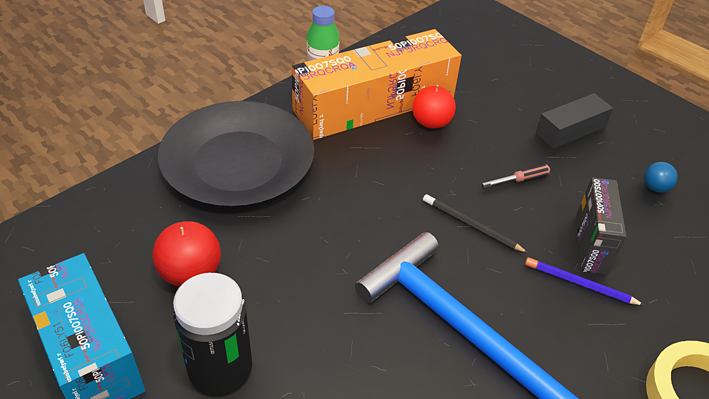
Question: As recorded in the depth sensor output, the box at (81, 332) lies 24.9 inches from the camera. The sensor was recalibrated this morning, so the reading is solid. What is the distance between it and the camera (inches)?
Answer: Using the given value, 24.9 inches.

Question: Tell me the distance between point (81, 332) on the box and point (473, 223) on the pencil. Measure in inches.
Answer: It comes to 17.6 inches.

